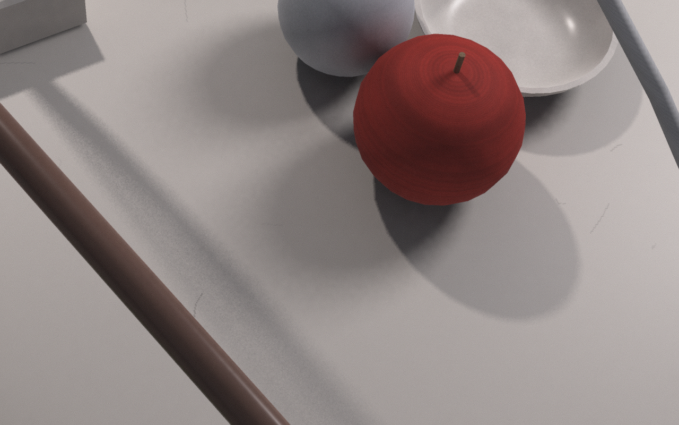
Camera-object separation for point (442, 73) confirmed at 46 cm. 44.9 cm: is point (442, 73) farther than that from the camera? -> yes
